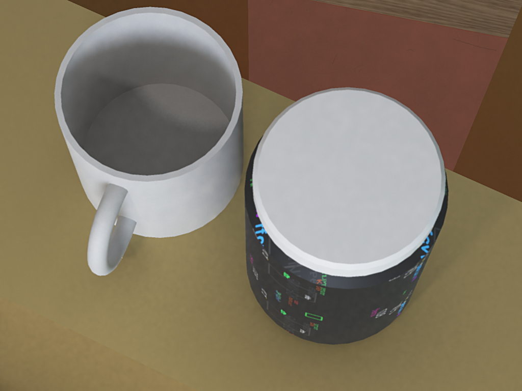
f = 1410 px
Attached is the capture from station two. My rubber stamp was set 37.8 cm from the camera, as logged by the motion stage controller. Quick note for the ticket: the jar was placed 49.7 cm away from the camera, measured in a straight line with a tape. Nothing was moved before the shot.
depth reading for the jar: 49.7 cm
